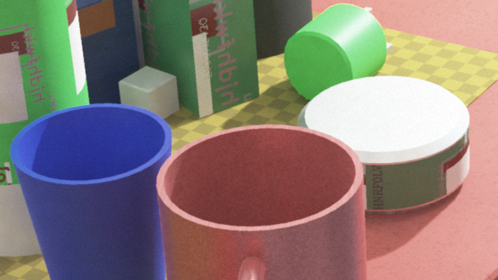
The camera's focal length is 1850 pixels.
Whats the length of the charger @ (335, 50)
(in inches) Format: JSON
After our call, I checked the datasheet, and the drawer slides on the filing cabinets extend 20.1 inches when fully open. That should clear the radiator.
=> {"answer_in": 2.2}
